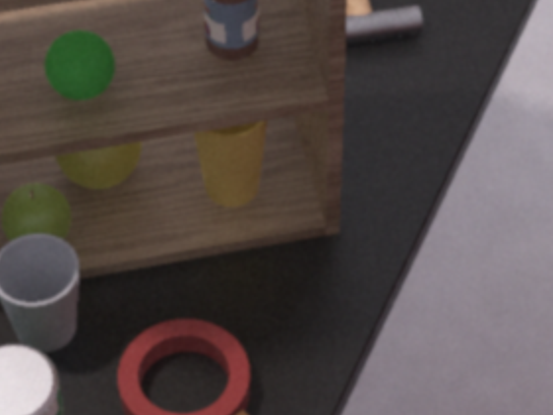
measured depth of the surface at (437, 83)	1.69 meters
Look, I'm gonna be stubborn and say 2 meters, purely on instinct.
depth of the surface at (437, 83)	1.69 meters
